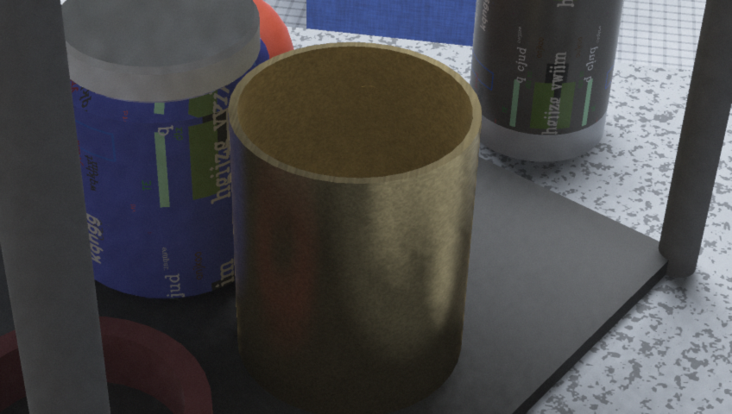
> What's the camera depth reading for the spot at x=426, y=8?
About 179.7 cm
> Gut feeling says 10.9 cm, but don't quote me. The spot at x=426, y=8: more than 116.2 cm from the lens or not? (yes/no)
Yes
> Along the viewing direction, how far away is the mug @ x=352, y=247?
About 46.4 cm
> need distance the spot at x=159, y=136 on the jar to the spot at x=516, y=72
About 18.9 cm
